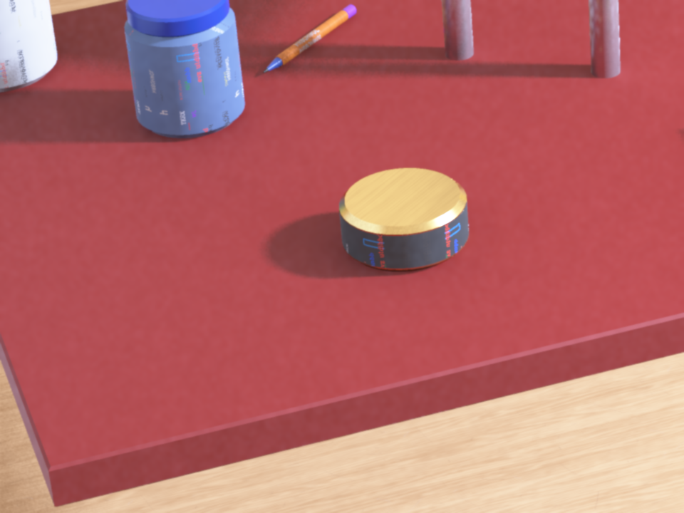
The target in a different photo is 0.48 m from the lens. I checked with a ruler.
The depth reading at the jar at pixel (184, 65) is 1.85 m.
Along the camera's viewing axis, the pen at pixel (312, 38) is 2 m out.
